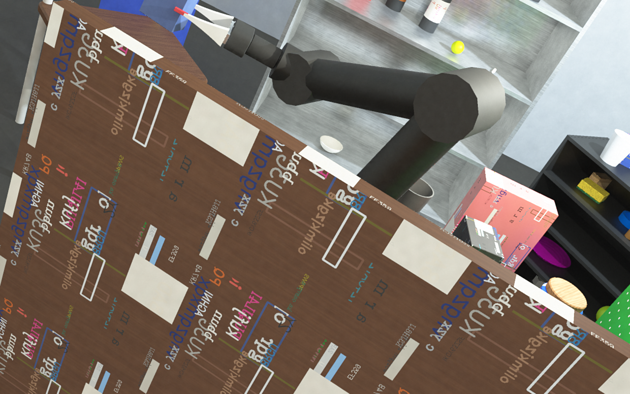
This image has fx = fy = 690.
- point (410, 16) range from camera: 95.6 inches
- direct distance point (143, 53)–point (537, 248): 89.9 inches
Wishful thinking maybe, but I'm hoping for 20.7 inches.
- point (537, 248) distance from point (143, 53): 89.9 inches
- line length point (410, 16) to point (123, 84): 78.4 inches
